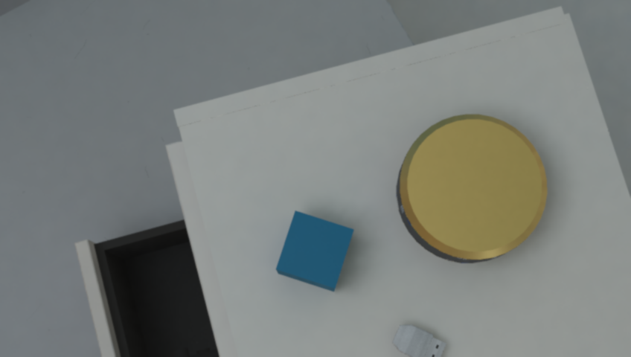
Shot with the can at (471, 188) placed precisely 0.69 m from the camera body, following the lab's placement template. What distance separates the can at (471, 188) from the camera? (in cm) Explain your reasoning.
Depth ≈ 69.0 cm (your figure)
Answer: 69.0 cm
